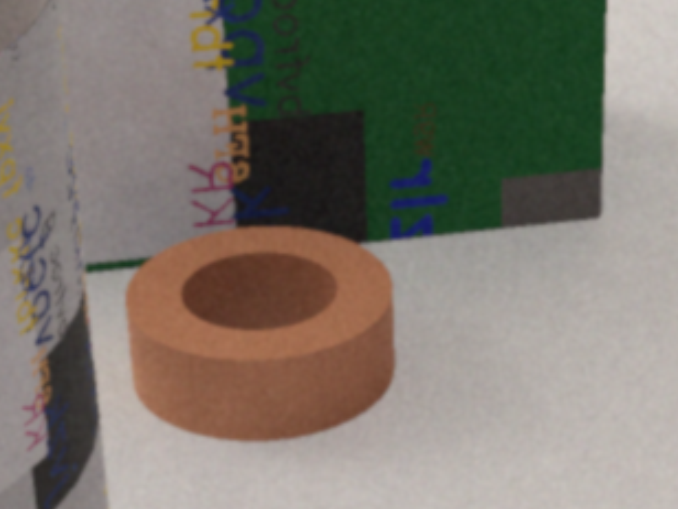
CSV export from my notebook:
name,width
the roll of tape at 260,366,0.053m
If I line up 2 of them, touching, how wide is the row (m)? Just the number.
0.106
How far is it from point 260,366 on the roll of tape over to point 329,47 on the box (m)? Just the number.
0.086
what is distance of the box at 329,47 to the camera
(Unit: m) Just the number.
0.529
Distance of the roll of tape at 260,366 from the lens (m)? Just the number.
0.479
